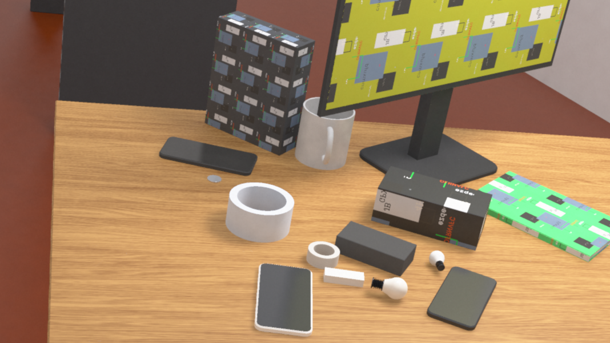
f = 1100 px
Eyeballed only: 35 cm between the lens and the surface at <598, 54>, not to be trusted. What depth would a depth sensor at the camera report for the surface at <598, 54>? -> 454 cm
